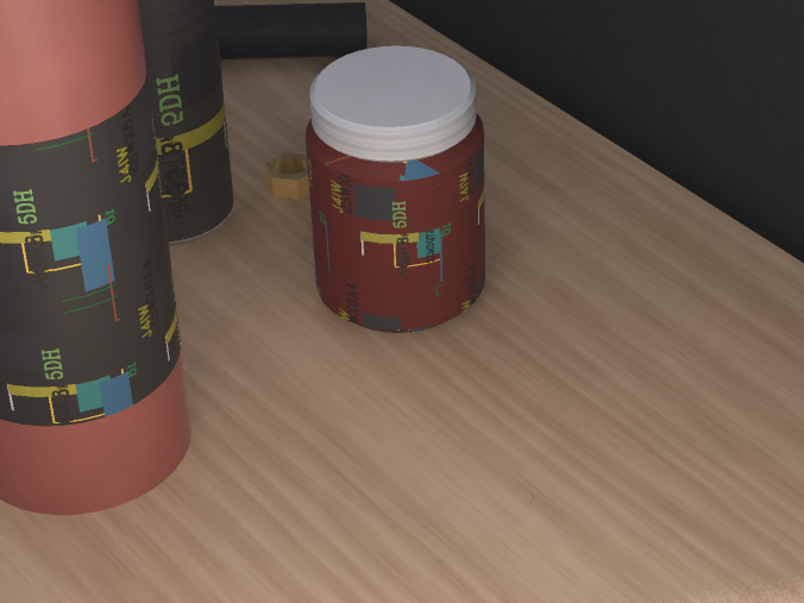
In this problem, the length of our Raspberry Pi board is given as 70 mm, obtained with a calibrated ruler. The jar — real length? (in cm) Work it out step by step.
Depth ≈ 75.5 cm
Opposite edges: (393, 46), (398, 332)
Apparent size = √((398 - 393)² + (332 - 46)²) = 286 px
Focal length ≈ 2010 px
True size = depth × apparent size / focal length = 75.5 × 286 / 2010 = 10.7 cm
